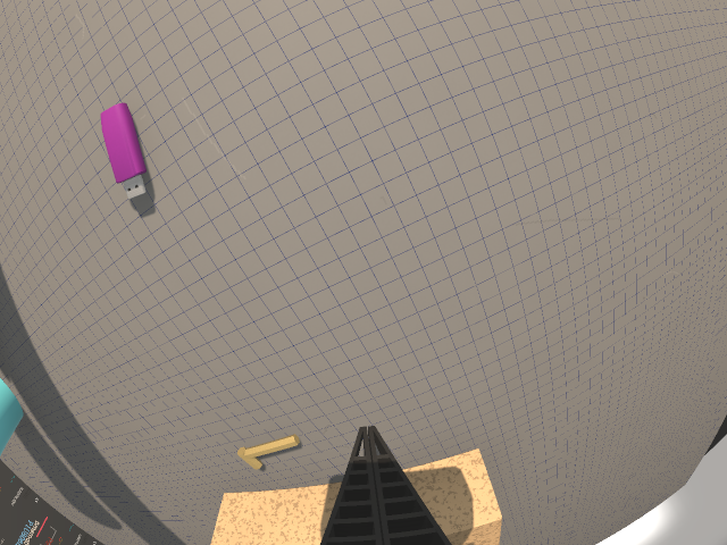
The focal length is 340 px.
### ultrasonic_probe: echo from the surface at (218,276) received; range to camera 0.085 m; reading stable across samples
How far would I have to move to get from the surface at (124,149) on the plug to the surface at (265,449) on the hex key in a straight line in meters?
It comes to 0.108 m.

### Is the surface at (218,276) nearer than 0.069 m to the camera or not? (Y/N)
N.

